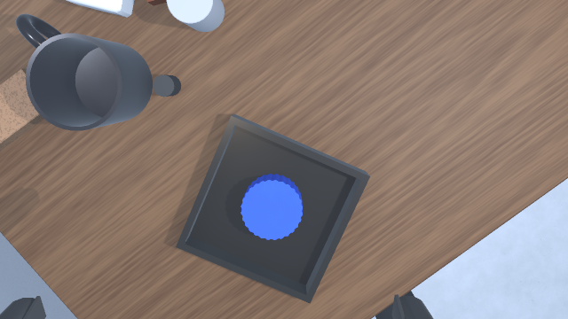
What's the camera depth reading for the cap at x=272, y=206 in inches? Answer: I'd say 16.3 inches.
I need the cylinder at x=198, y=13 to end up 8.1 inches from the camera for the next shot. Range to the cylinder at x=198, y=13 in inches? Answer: 14.2 inches, roughly.
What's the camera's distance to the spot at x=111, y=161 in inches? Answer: 17.4 inches.
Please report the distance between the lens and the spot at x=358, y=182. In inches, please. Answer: The camera is 16.7 inches from the spot at x=358, y=182.
